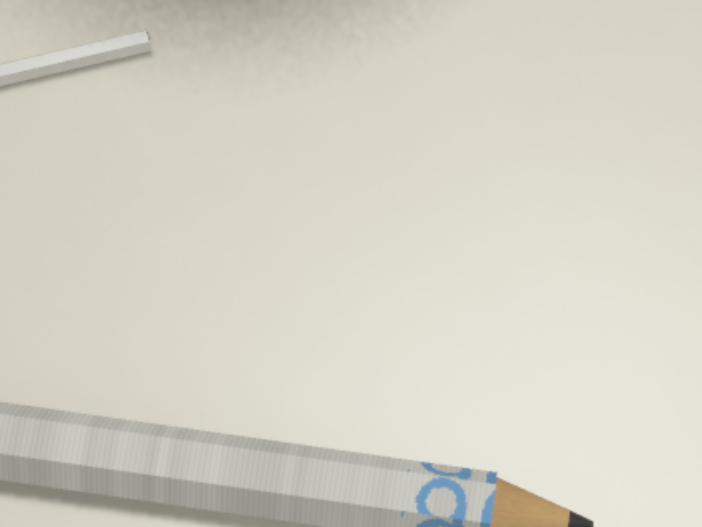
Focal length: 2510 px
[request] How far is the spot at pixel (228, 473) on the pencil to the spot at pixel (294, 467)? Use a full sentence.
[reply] A string stretched from the spot at pixel (228, 473) on the pencil to the spot at pixel (294, 467) would measure 0.3 in.
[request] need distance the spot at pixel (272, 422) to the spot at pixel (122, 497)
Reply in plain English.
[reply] Straight-line distance, the spot at pixel (272, 422) to the spot at pixel (122, 497): 0.9 in.
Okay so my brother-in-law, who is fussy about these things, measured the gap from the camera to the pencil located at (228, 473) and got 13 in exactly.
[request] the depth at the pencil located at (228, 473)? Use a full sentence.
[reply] Relative to the camera, the pencil located at (228, 473) sits at a depth of 13 in.
